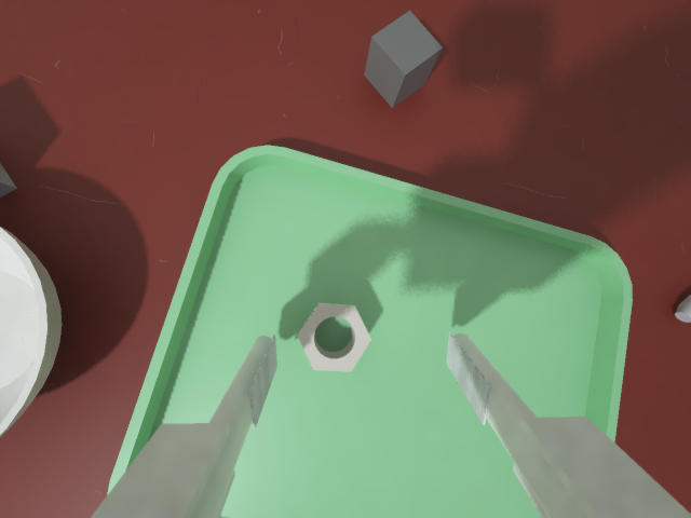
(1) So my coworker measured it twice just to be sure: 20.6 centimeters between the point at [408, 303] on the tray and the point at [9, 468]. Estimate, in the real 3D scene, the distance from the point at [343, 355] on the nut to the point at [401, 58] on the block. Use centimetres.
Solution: 15.1 centimeters
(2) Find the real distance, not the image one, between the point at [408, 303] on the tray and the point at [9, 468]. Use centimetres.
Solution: No need to estimate: it's 20.6 centimeters.
